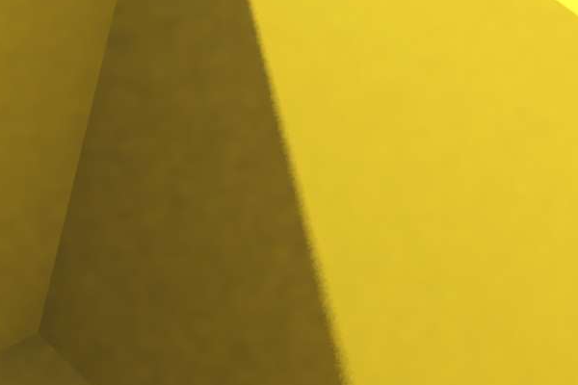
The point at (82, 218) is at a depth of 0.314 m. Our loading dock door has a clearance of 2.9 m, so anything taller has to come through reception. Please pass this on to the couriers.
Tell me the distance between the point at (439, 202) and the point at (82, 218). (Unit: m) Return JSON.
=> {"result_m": 0.097}
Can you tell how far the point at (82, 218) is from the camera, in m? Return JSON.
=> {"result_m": 0.314}
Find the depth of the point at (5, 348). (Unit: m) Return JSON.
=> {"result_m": 0.335}
